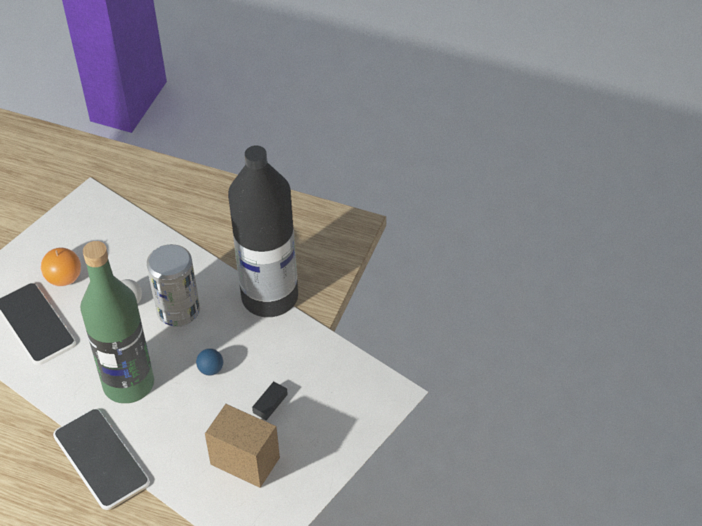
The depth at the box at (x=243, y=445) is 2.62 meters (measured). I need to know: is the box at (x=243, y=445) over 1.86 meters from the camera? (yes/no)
Yes

